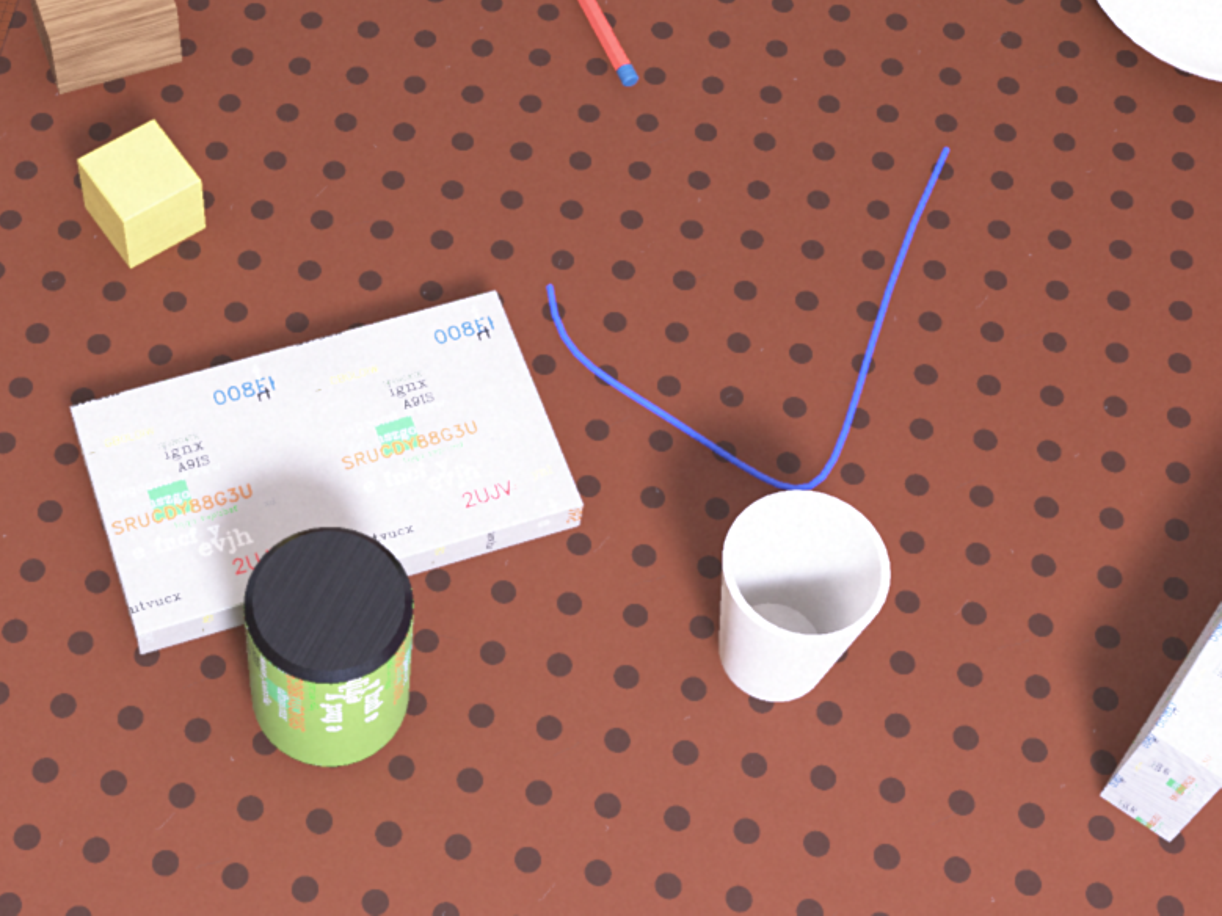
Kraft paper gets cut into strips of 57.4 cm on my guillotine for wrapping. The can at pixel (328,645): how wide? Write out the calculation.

Depth ≈ 101.4 cm
Edge pixels: (247, 647), (410, 647)
Size in the image = 410 − 247 = 163 px
Focal length ≈ 2360 px
Actual size = depth × size in the image ÷ focal length = 101.4 × 163 ÷ 2360 = 7.0 cm
